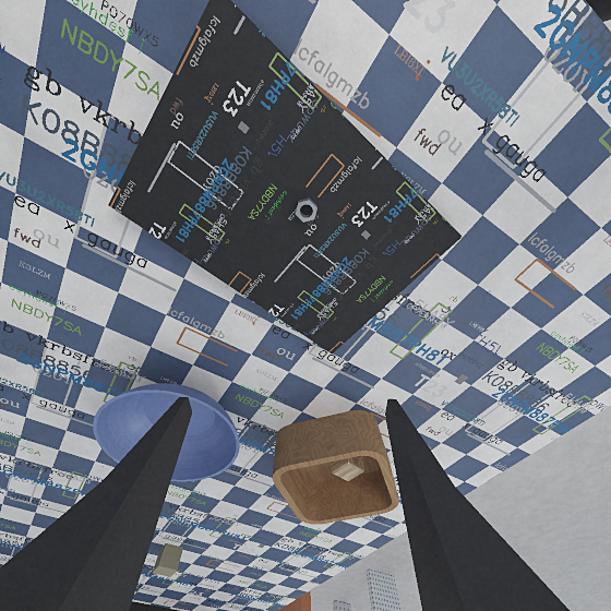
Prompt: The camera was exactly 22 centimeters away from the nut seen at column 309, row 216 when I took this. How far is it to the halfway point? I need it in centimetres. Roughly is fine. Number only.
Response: 11

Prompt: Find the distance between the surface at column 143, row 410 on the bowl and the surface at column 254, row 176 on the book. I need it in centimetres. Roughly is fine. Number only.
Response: 28

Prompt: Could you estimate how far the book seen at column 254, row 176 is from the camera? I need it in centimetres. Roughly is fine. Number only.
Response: 21

